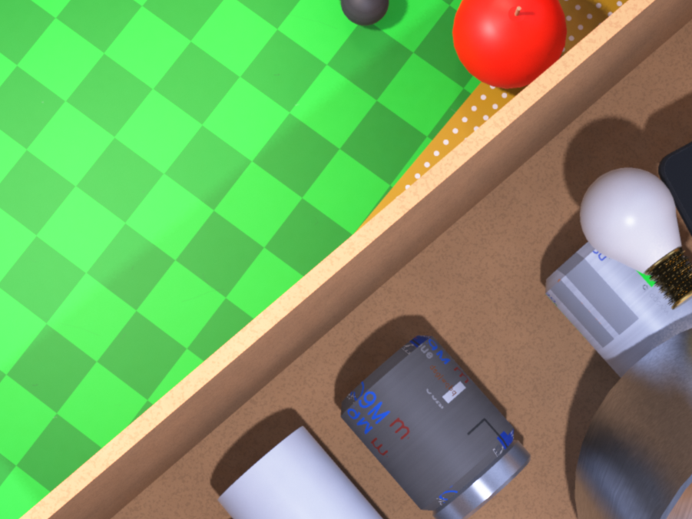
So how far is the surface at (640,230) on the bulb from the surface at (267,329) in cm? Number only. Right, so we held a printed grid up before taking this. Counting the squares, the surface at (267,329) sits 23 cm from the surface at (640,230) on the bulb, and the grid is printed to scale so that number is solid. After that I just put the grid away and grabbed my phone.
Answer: 23
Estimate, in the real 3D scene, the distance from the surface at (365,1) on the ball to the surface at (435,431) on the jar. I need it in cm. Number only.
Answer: 28
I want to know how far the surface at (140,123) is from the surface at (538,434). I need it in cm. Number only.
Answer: 32
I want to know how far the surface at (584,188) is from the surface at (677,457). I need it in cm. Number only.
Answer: 25
